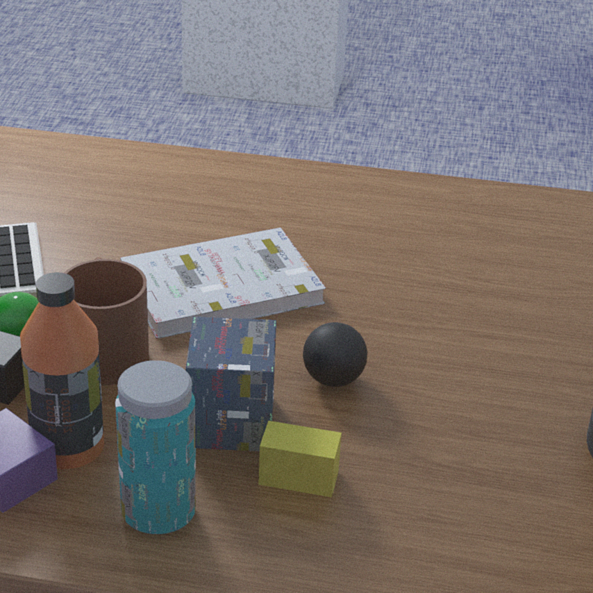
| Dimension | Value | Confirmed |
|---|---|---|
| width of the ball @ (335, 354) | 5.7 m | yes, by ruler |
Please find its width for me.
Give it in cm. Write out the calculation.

5.7 m can't be right, so I'll go by the picture.
Depth: about 118.2 cm
Edge pixels: (303, 354), (366, 354)
Size in the image = 366 - 303 = 63 px
Focal length: about 1330 px
Actual size = depth * size in the image / focal length = 118.2 * 63 / 1330 = 5.6 cm
